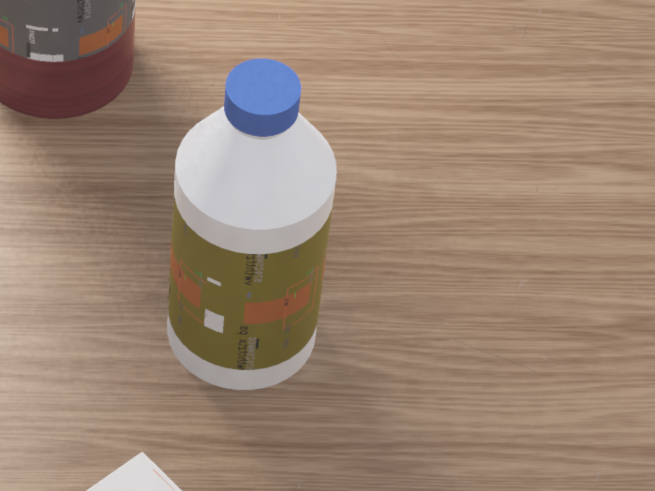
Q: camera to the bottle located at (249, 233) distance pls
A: 102.9 cm
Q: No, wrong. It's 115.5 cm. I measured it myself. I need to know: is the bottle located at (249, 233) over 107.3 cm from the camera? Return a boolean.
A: True
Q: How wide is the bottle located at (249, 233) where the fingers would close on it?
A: 7.3 cm
